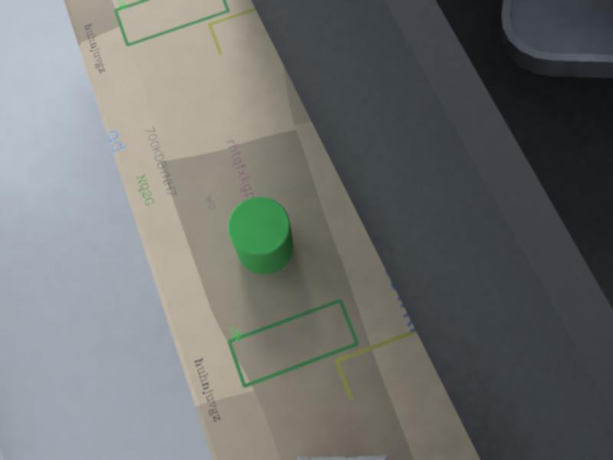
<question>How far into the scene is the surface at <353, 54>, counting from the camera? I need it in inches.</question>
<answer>About 9.6 in</answer>
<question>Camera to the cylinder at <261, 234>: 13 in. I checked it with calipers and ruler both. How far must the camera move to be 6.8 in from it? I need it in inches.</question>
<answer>6.2 in</answer>
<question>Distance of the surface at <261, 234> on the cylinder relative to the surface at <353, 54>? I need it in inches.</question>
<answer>About 4 in</answer>
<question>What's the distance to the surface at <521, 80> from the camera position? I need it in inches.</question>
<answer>About 14.9 in</answer>
